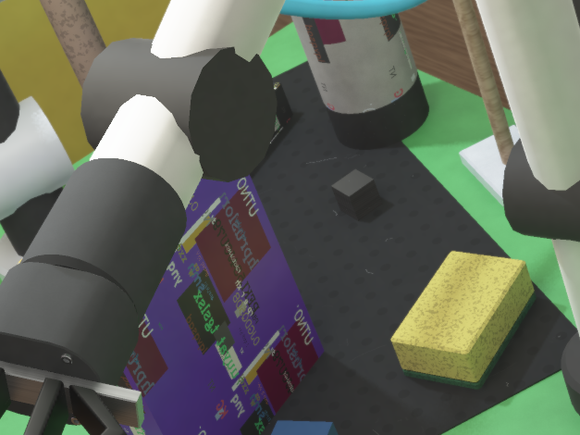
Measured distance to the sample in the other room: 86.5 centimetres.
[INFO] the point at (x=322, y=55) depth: 128.2 centimetres
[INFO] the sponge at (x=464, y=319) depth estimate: 105.7 centimetres
